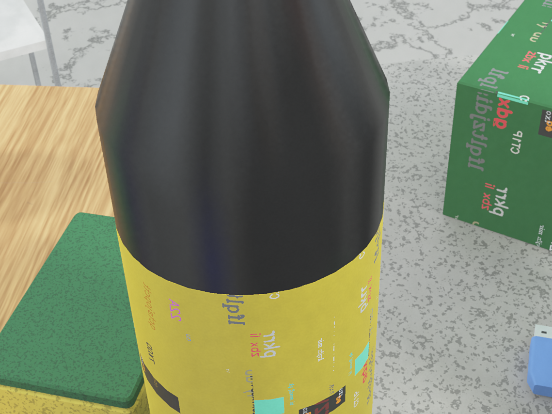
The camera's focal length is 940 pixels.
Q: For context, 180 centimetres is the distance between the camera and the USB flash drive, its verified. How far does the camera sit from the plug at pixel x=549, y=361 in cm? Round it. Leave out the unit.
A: 40
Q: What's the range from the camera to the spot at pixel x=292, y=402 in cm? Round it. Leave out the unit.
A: 27
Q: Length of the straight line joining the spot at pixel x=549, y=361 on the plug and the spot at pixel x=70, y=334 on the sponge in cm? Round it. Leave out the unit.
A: 20
